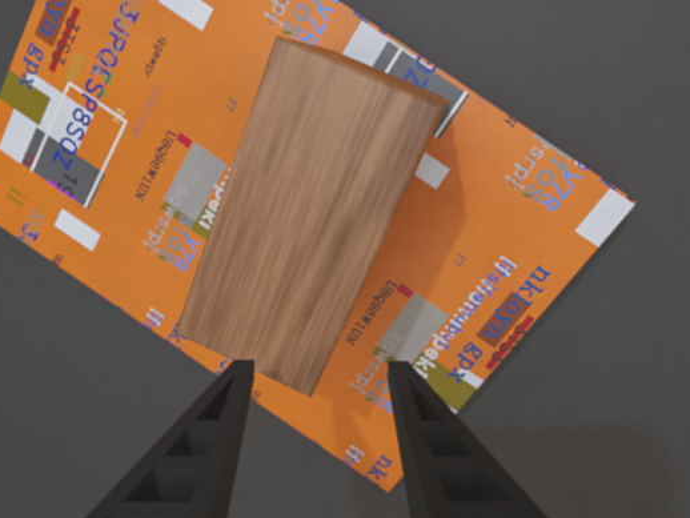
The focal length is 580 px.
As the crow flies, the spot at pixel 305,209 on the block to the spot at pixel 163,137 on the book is 0.093 m.
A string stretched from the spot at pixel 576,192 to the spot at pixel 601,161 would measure 0.024 m.
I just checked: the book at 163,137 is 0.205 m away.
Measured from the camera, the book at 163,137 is 0.205 m away.
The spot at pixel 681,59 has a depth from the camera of 0.186 m.
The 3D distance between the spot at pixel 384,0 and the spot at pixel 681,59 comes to 0.098 m.
